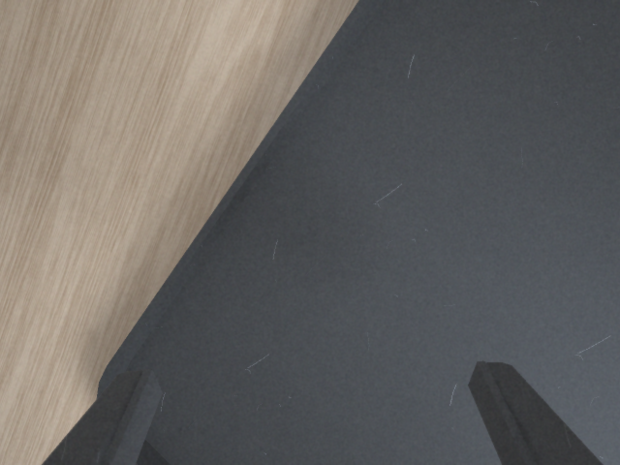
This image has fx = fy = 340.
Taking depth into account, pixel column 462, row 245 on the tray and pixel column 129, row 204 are 15 cm apart.
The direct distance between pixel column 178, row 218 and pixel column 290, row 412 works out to 9.9 cm.
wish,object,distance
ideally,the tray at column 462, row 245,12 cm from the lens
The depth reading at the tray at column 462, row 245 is 13 cm.
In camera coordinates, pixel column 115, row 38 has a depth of 16.4 cm.
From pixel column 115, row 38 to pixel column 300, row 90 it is 10.2 cm.
